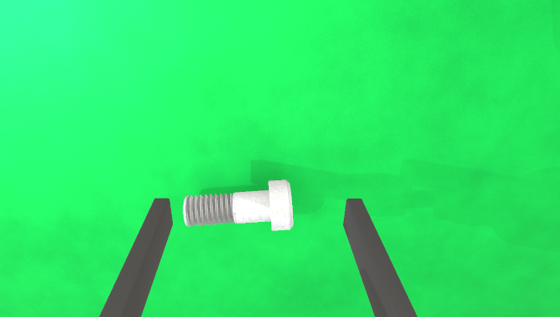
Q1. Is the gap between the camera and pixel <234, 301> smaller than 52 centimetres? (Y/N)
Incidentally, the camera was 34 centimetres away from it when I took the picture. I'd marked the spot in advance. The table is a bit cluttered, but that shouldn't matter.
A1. Y.

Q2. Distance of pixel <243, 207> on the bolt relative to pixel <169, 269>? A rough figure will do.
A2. Approx. 12 centimetres.

